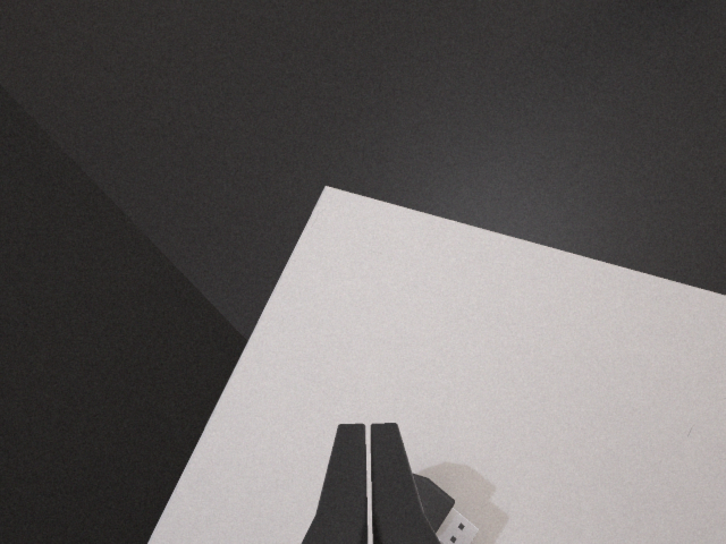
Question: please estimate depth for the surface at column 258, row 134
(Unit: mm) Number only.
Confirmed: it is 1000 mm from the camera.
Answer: 1000

